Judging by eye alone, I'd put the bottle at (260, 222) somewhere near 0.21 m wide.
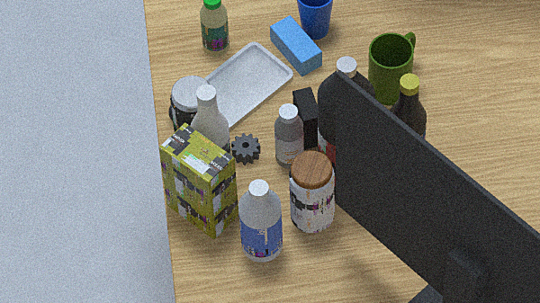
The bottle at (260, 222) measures 0.06 m across.
